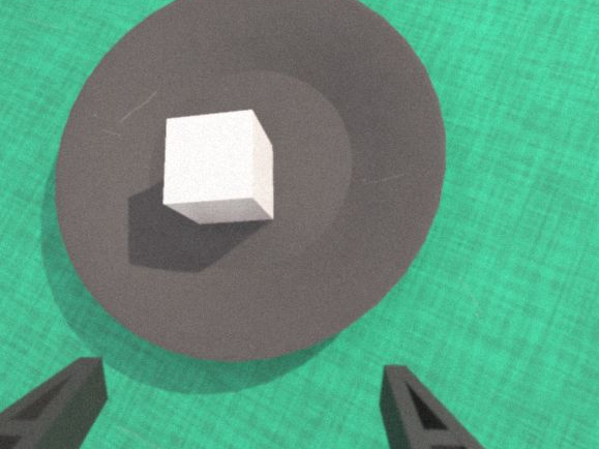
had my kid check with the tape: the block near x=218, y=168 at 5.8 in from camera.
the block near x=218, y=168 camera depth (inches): 5.8
